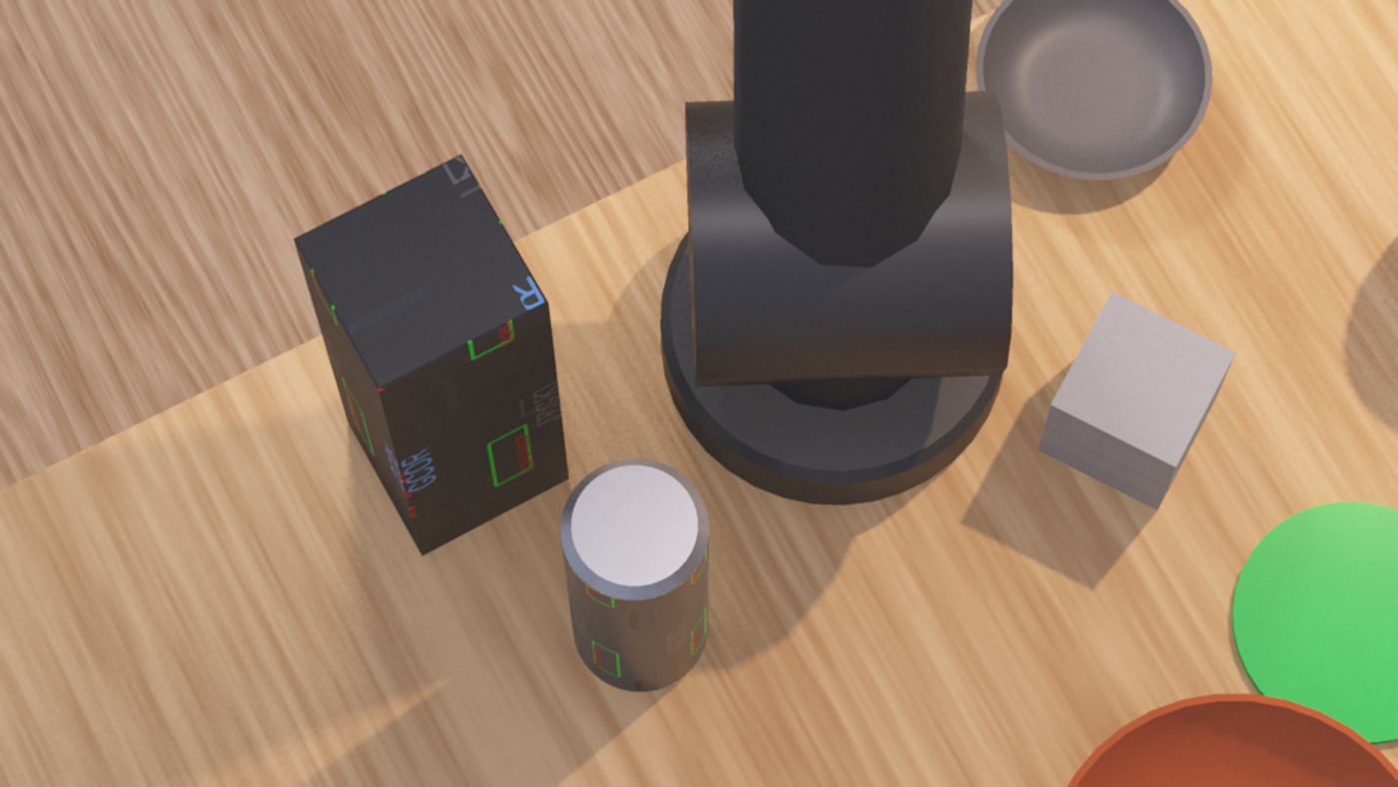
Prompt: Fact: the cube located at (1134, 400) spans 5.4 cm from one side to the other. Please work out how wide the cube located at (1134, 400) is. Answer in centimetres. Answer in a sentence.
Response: The cube located at (1134, 400) has a width of 5.4 cm.

